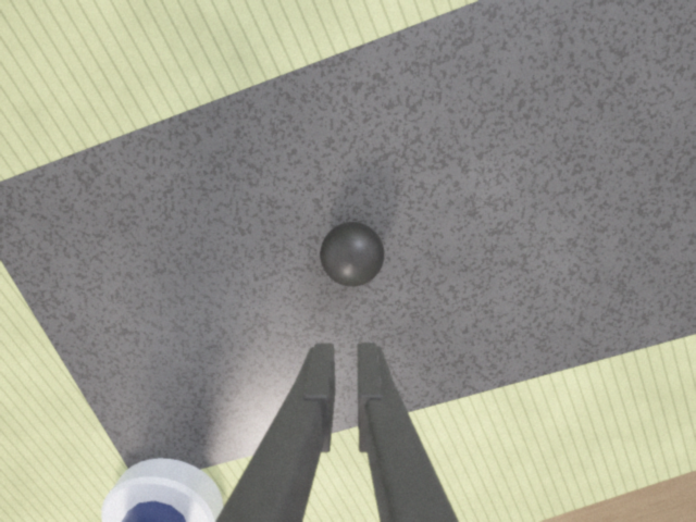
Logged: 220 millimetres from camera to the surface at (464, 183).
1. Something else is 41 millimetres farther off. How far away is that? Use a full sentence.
It works out to 261 millimetres.
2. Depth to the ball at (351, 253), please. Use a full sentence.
The camera sees the ball at (351, 253) at a depth of 192 millimetres.
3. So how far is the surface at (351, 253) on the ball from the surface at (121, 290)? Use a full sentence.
The segment joining the surface at (351, 253) on the ball and the surface at (121, 290) has a length of 171 millimetres.
